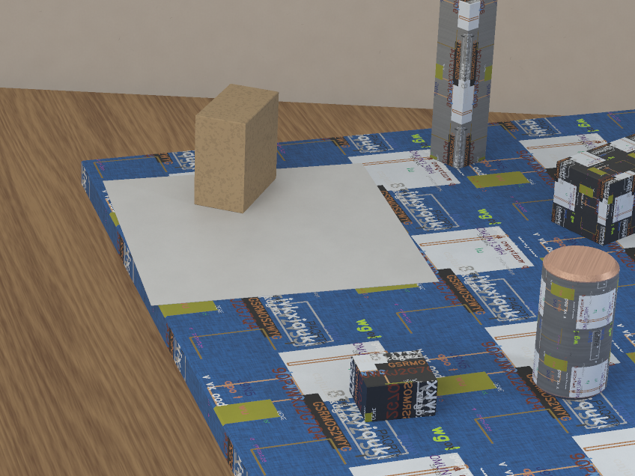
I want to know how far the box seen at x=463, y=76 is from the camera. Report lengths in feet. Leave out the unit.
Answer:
7.5
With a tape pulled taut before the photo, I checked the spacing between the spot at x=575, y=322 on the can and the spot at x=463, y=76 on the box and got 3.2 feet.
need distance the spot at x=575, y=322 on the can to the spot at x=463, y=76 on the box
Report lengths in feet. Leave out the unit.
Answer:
3.2
